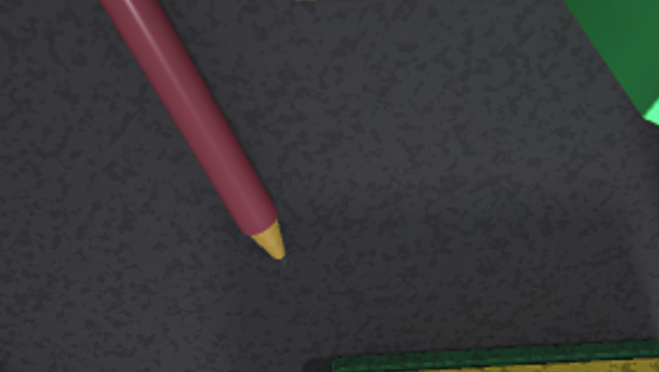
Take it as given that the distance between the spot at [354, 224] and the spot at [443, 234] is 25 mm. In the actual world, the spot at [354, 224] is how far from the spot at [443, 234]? 25 mm
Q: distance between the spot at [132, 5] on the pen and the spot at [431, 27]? around 68 mm
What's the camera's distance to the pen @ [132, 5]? around 188 mm
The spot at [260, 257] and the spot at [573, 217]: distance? around 86 mm
